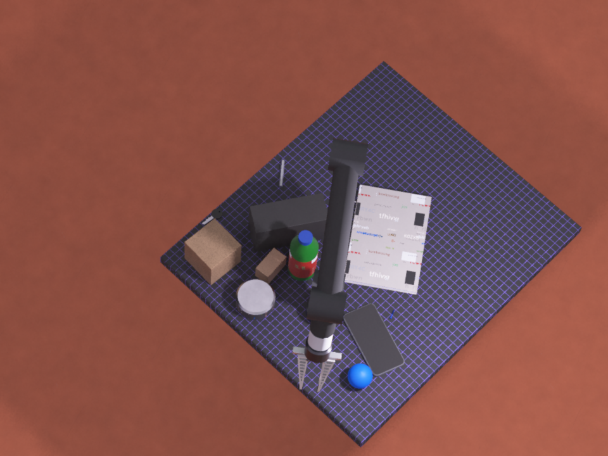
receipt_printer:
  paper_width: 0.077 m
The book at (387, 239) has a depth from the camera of 4 m.
